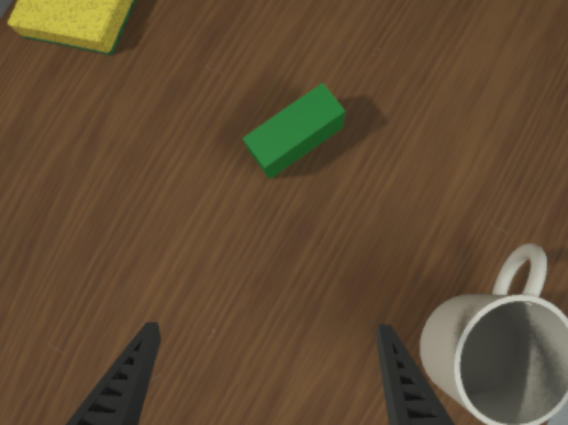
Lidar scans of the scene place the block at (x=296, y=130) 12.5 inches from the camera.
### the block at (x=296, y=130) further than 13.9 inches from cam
no

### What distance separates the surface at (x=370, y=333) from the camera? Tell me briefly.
It's 13.1 inches away.

